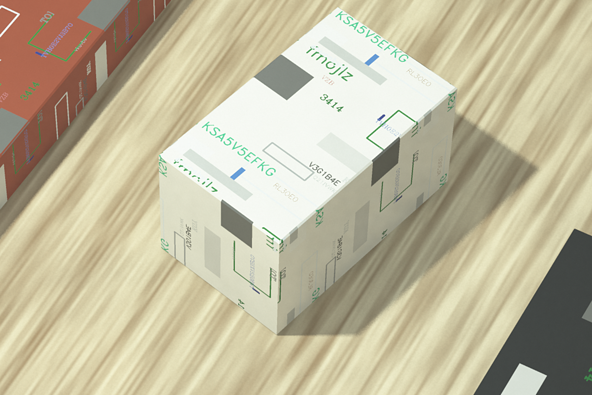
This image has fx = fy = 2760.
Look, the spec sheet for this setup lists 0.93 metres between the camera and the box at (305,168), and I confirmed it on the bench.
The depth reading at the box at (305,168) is 0.93 metres.
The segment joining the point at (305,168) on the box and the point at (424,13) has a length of 0.137 metres.
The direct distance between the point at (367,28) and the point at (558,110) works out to 0.091 metres.
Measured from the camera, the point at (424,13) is 1.045 metres away.
